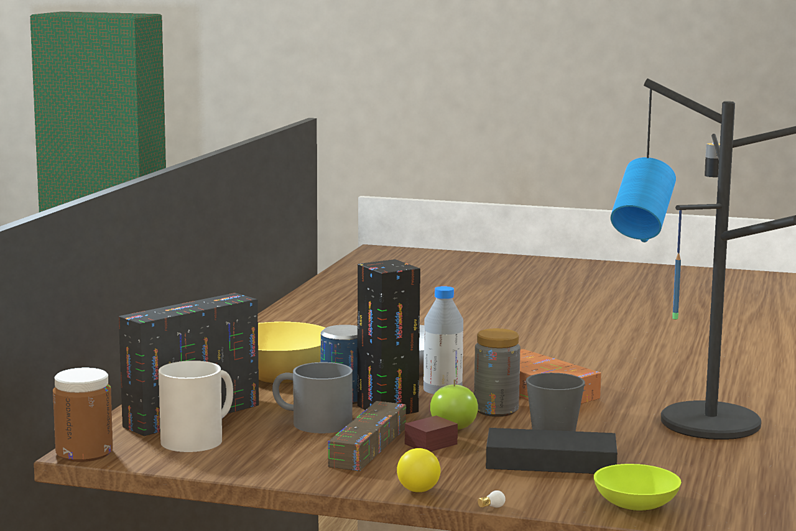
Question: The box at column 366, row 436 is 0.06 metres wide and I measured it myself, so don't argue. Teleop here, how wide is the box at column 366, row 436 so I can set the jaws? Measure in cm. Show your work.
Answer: Real span ≈ 6.0 cm (from the question)
There's nothing to calculate: the width is 6.0 cm.
